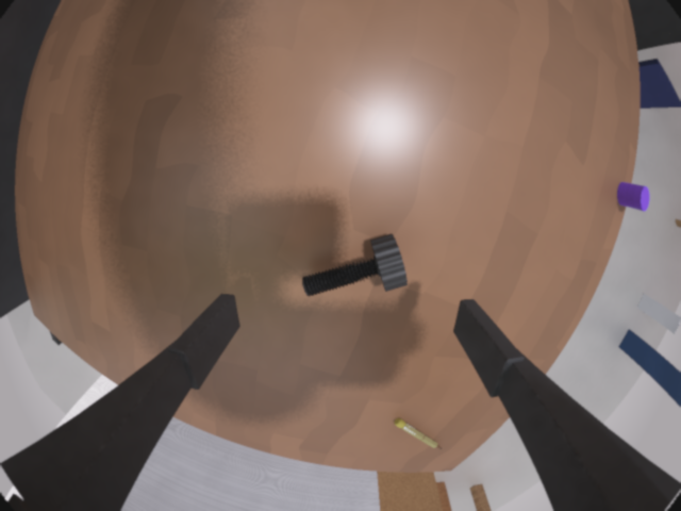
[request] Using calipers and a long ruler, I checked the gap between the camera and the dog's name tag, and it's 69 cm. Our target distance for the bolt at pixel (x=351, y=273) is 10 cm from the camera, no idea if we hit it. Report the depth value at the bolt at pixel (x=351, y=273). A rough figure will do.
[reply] about 13 cm
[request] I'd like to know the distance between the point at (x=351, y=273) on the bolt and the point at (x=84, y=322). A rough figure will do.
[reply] about 30 cm
